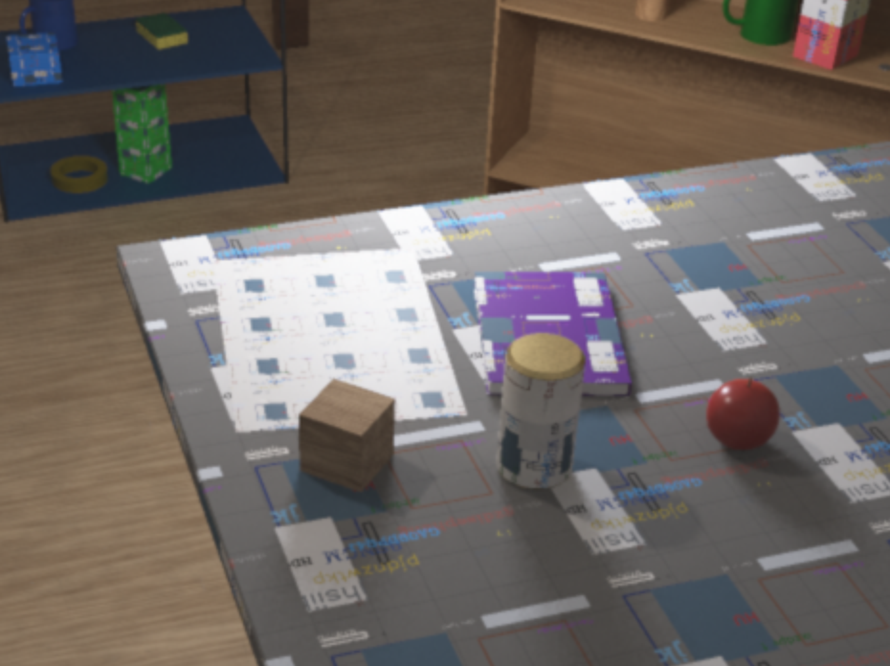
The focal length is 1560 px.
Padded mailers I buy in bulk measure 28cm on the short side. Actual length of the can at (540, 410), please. 13cm
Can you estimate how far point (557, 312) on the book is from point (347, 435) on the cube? 33cm
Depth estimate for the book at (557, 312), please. 153cm
